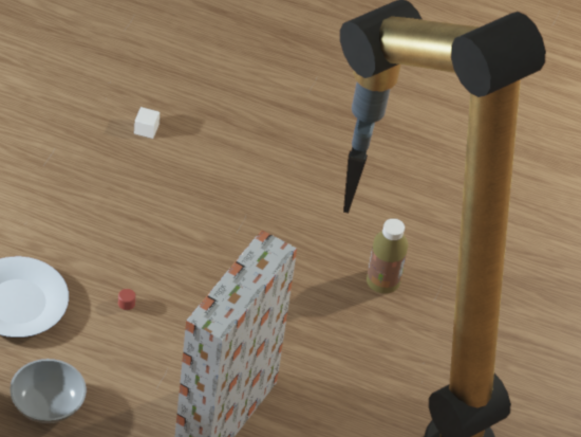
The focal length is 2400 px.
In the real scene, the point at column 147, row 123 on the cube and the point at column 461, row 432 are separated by 77 cm, point to point.
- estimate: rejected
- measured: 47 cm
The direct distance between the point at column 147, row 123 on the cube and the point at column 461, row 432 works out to 47 cm.
